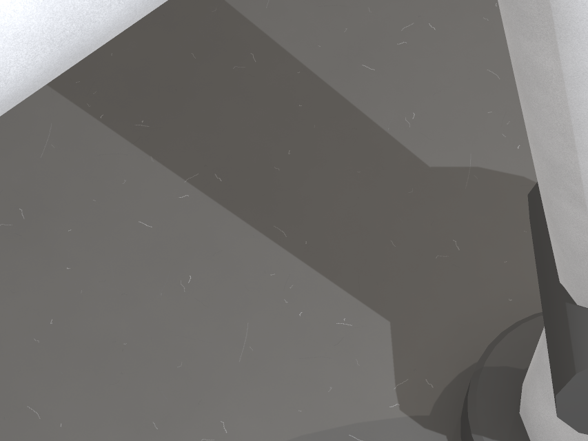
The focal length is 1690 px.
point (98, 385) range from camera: 93 cm
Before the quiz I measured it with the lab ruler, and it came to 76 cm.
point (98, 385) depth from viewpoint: 76 cm
